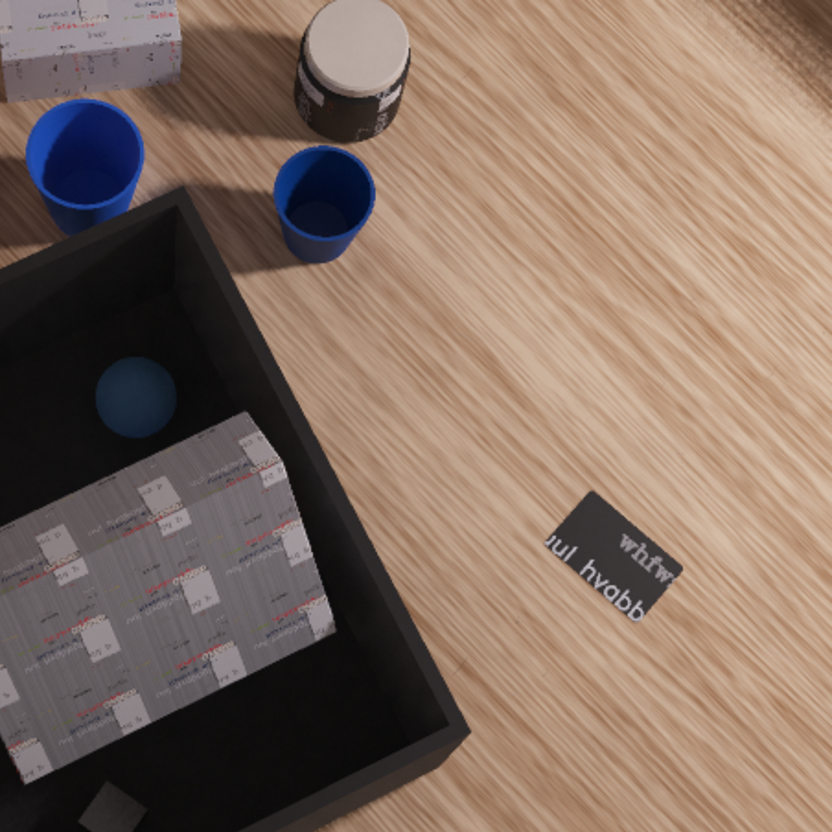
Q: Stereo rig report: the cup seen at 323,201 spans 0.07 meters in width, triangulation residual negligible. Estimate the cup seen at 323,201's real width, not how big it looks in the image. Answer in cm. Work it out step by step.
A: True span: about 7.0 cm (as stated)
Answer: 7.0 cm
